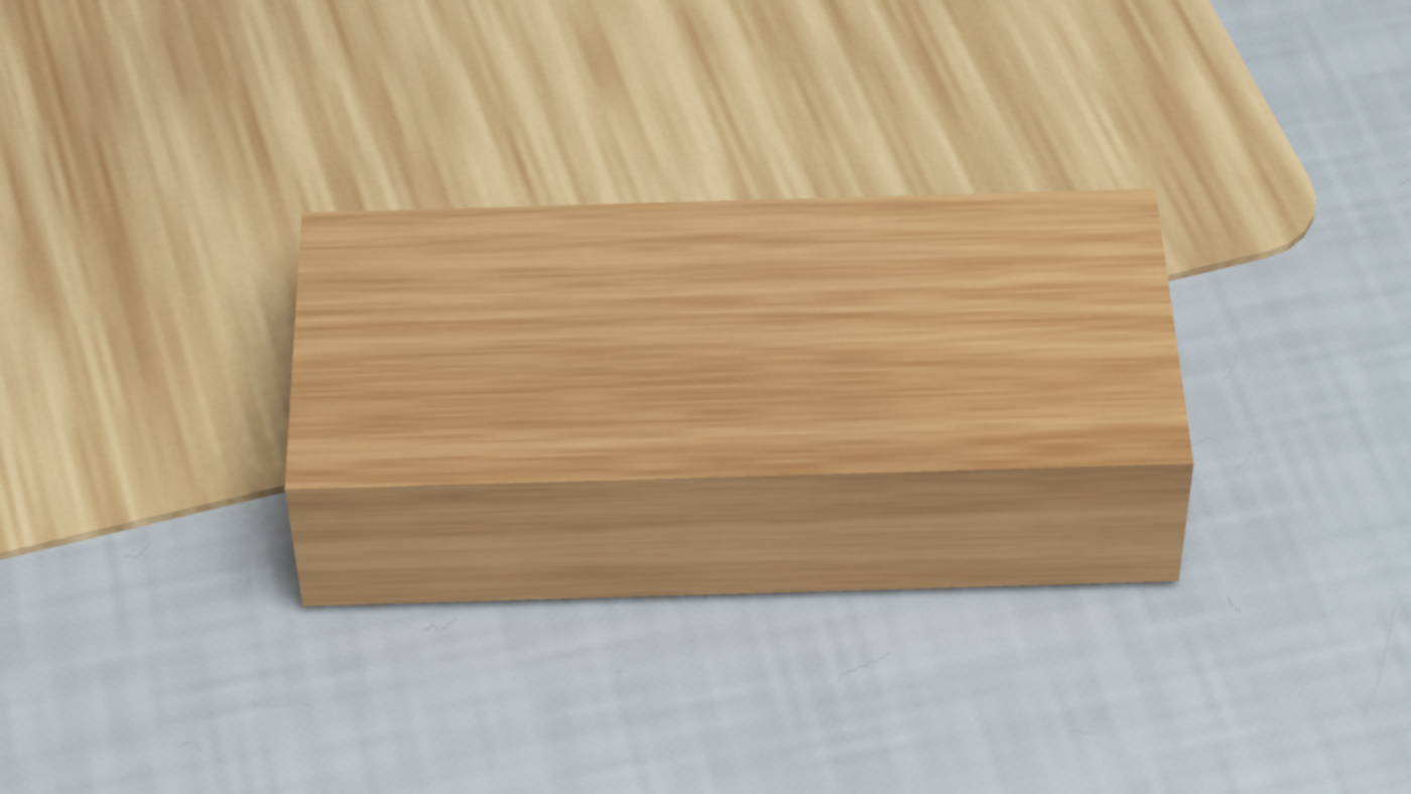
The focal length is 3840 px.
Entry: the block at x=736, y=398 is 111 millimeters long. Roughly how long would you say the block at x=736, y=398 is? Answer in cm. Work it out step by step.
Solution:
Real span = 11.1 cm (your figure)
Answer: 11.1 cm
